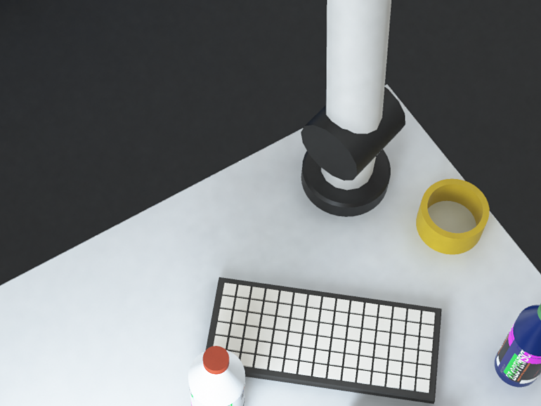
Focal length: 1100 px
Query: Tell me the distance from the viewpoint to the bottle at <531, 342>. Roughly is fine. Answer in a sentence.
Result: The camera sees the bottle at <531, 342> at a depth of 1.3 metres.
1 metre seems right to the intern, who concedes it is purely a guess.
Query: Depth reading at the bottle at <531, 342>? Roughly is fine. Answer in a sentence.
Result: Measured from the camera, the bottle at <531, 342> is 1.3 metres away.
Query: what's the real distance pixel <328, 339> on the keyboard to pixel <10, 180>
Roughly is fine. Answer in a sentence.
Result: The straight-line distance between pixel <328, 339> on the keyboard and pixel <10, 180> is 1.1 metres.
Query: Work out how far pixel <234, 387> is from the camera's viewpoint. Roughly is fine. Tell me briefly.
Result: Pixel <234, 387> is at a depth of 1.3 metres.
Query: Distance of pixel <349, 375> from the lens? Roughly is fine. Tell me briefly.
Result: Pixel <349, 375> is at a depth of 1.4 metres.
